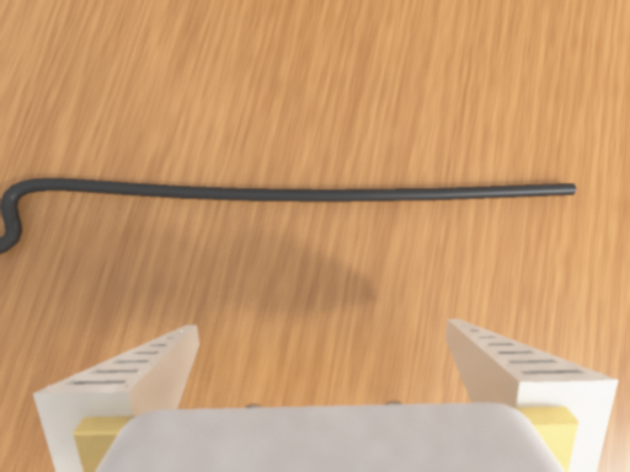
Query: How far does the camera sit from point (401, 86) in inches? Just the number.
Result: 7.8
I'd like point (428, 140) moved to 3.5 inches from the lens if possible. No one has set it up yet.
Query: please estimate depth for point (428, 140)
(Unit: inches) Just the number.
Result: 7.7
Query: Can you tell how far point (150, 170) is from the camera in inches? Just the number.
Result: 7.3
